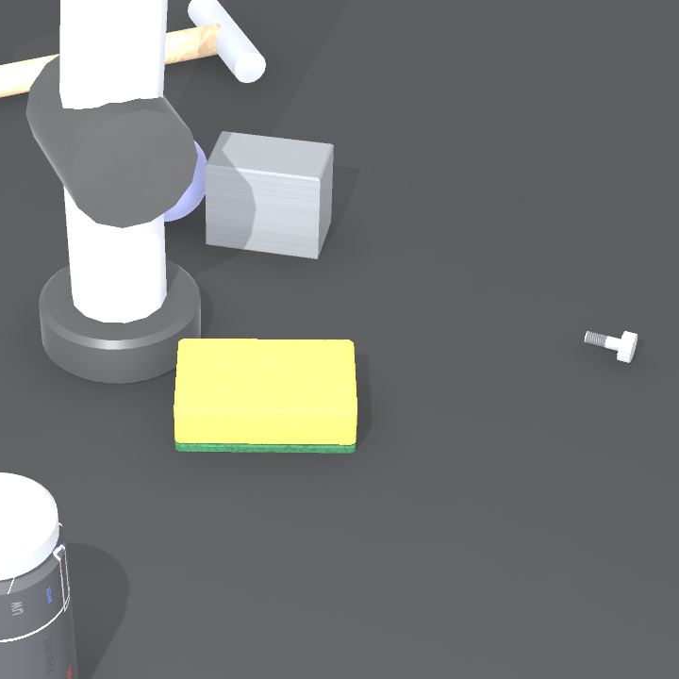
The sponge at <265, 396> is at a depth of 106.2 centimetres.
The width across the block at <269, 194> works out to 8.6 centimetres.
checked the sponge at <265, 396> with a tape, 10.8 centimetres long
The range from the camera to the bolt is 112.3 centimetres.
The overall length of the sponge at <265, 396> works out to 10.8 centimetres.
